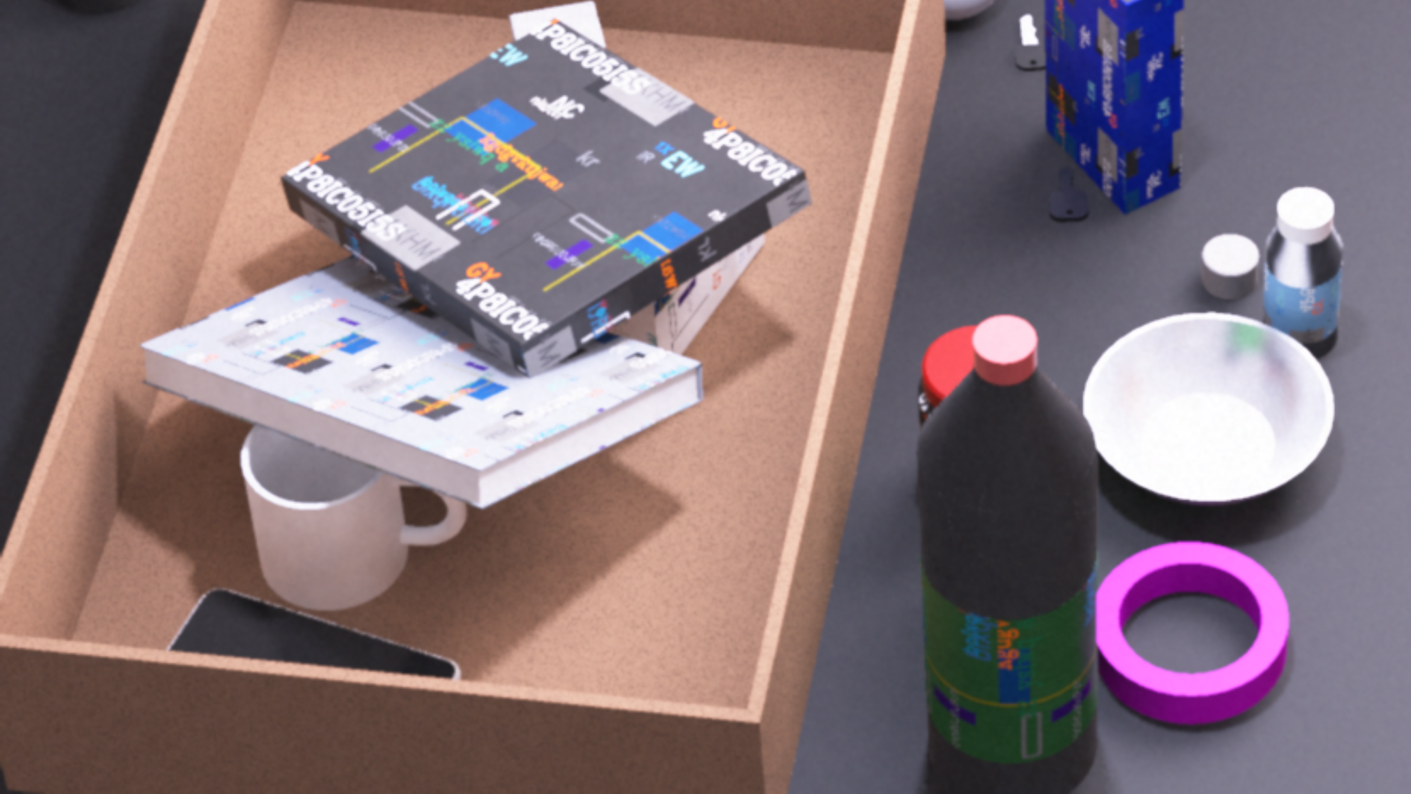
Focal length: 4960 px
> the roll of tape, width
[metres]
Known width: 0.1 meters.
From what you told me, 0.1 meters.
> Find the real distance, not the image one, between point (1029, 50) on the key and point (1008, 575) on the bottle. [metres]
I get 0.6 meters.
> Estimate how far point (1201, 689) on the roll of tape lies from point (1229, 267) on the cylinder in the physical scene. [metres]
Straight line: 0.31 meters.
